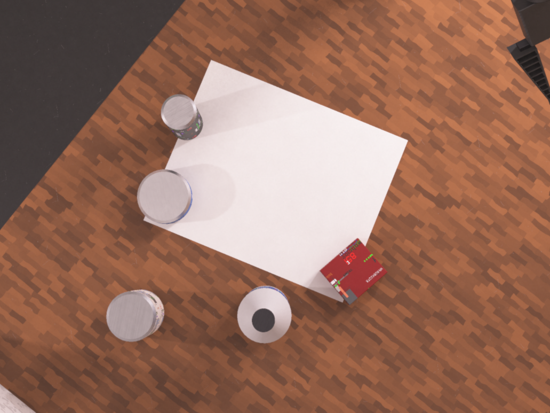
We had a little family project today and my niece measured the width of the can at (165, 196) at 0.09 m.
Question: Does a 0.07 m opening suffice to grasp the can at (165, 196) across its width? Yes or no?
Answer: no

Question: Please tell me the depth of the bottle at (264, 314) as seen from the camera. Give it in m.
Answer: The bottle at (264, 314) sits 1.33 m from the camera.

